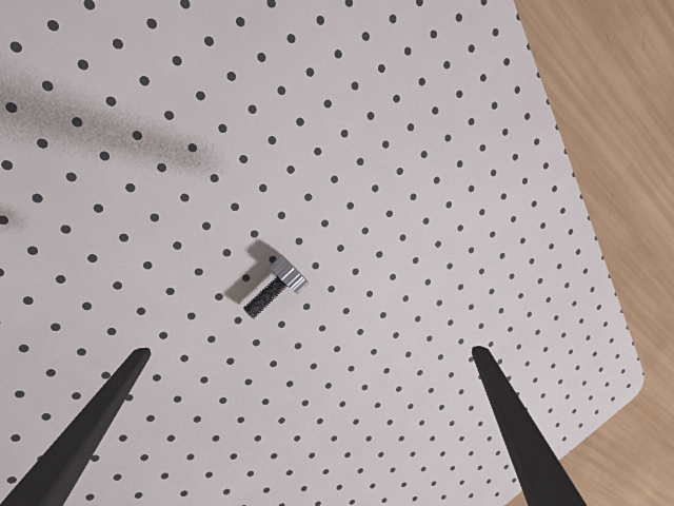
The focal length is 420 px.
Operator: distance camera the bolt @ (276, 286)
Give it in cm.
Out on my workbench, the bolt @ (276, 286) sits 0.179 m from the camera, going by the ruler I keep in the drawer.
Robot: Using the given value, 17.9 cm.
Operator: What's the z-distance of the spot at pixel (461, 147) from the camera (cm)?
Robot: The camera is 20.1 cm from the spot at pixel (461, 147).
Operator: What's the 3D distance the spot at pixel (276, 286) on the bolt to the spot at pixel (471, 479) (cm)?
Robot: It comes to 18.2 cm.
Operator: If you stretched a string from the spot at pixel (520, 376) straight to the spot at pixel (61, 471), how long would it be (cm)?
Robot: It comes to 23.3 cm.
